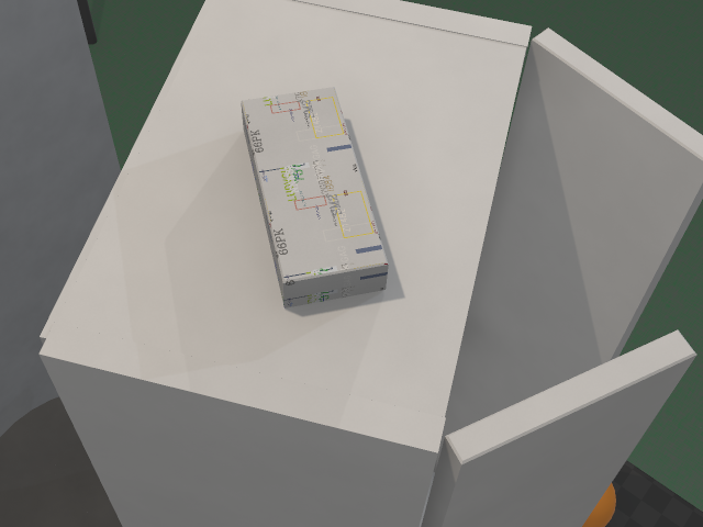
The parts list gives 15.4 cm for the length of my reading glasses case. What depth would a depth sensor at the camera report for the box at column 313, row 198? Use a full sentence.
The distance from the camera to the box at column 313, row 198 is 45.1 cm.
